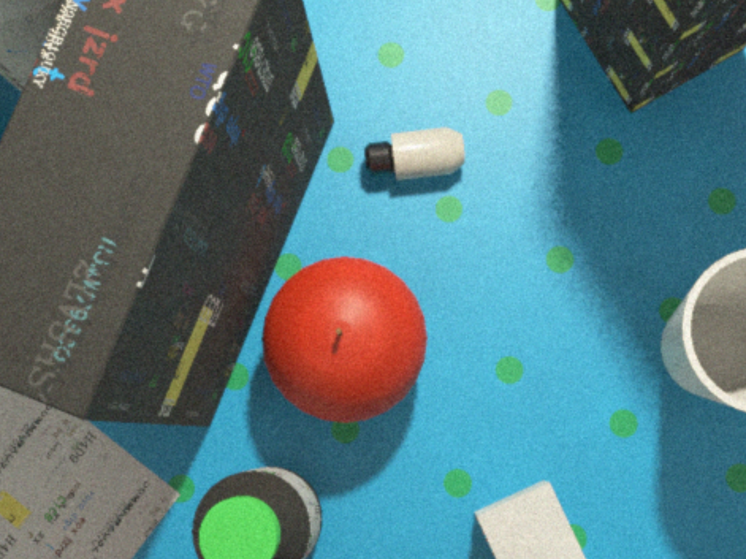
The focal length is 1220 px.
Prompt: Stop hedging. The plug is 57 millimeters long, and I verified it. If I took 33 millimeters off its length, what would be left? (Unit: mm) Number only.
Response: 24

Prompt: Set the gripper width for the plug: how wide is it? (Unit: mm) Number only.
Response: 26

